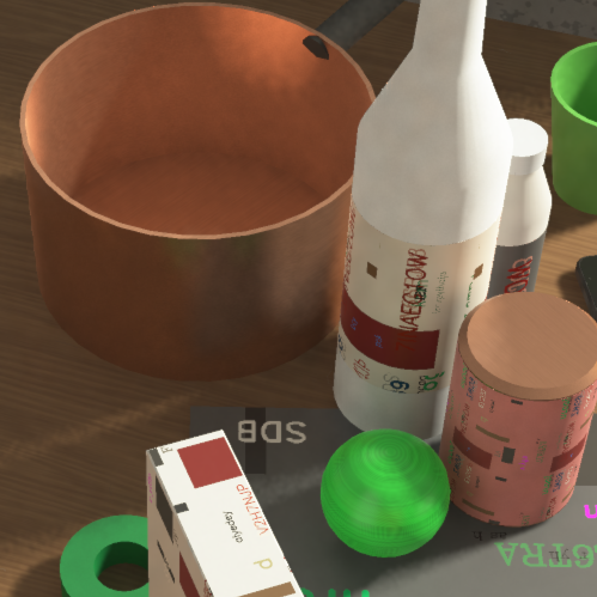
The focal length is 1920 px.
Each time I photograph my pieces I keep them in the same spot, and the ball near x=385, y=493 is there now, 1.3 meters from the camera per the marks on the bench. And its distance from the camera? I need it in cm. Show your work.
Distance ≈ 130.0 cm, as given
So the depth is 130.0 cm.
